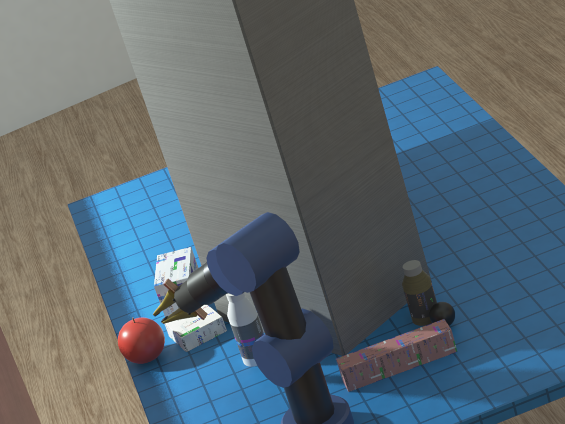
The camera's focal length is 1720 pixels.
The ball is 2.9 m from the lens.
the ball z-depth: 2.9 m.
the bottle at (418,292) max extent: 0.12 m.
